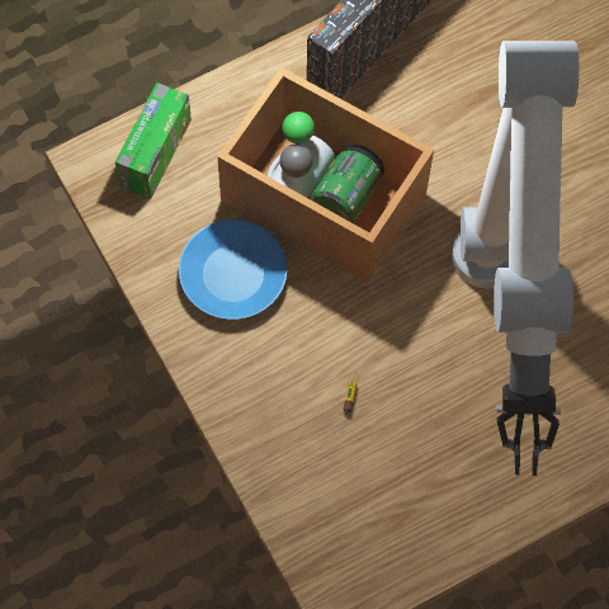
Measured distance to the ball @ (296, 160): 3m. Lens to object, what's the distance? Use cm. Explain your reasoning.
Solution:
Distance from the camera ≈ 300.0 cm (as stated)
So the depth is 300.0 cm.
